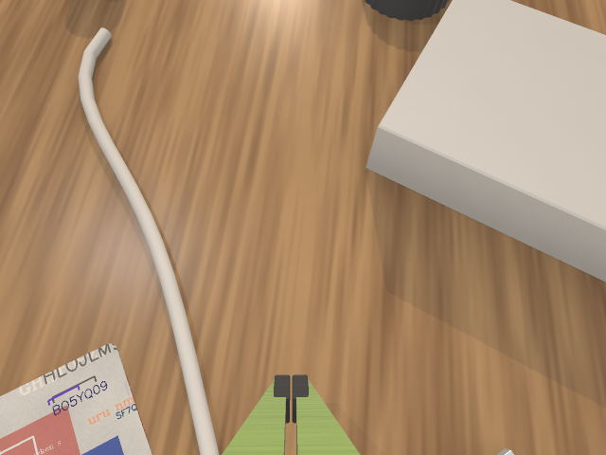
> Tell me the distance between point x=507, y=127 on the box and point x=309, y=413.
Around 138 mm.
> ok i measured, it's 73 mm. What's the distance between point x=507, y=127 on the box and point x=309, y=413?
73 mm.
